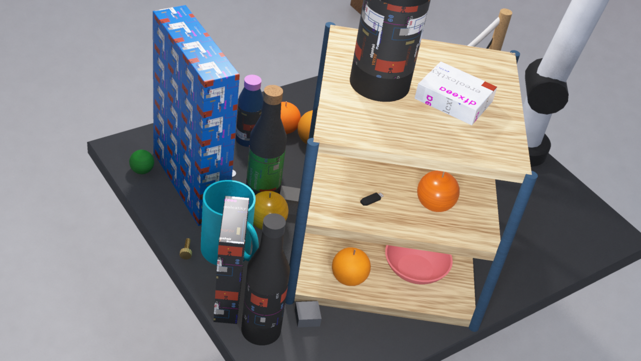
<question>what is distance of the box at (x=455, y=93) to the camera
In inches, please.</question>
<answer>Roughly 48.8 inches</answer>
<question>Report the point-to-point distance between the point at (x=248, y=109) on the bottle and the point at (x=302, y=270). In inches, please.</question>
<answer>Roughly 13.2 inches</answer>
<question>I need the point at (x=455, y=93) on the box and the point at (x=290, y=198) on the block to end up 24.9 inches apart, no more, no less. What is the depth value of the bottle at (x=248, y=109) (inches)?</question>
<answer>Roughly 62.3 inches</answer>
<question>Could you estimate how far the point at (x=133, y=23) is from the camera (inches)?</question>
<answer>Roughly 119.2 inches</answer>
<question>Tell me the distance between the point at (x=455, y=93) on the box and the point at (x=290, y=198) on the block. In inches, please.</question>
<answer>Roughly 15.3 inches</answer>
